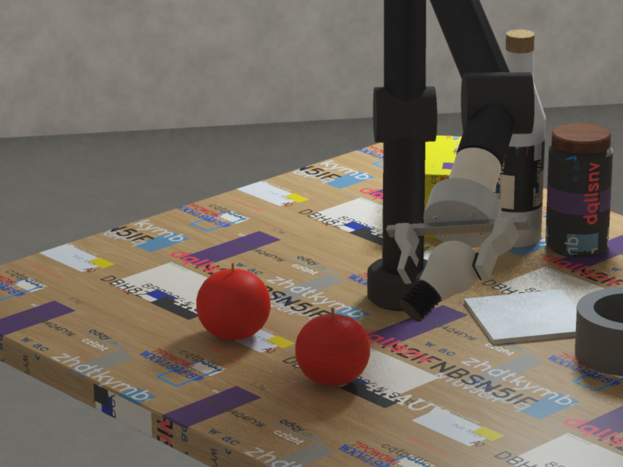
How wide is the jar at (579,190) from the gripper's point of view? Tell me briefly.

Just about 0.07 metres.

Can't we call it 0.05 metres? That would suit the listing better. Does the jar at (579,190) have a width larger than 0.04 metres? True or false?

True.

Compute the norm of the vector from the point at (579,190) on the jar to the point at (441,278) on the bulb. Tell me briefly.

approx 0.57 metres

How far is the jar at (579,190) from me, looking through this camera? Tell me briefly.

Looks like 2.62 metres.

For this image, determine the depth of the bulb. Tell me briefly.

Approximately 2.08 metres.

